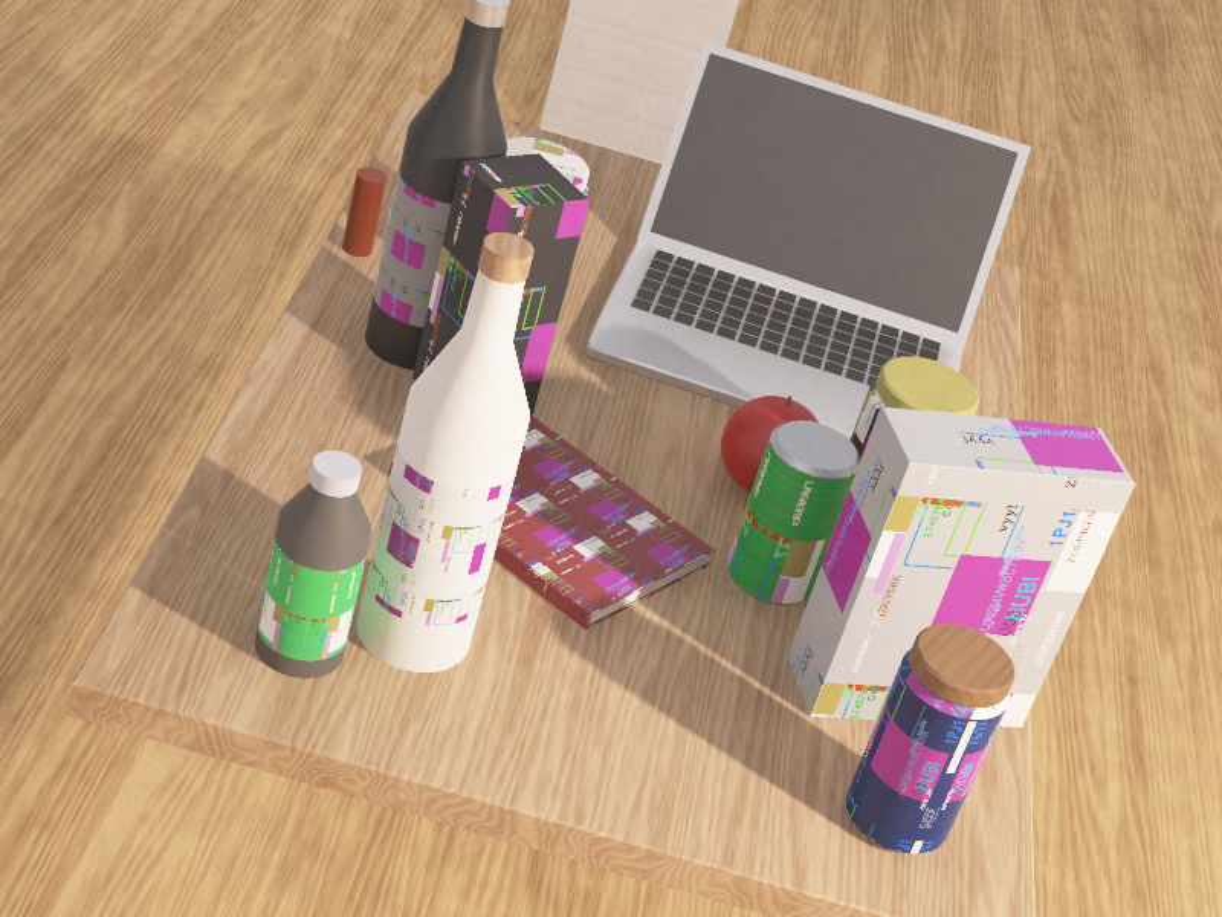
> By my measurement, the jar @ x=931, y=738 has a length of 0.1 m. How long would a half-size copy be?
0.05 m.
